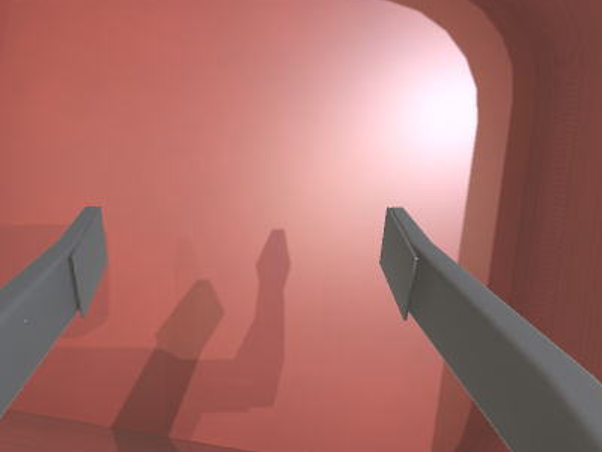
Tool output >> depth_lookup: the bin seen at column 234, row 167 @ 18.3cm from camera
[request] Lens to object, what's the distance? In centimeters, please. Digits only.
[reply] 18.3
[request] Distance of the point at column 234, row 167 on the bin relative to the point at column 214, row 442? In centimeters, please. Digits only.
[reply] 9.5
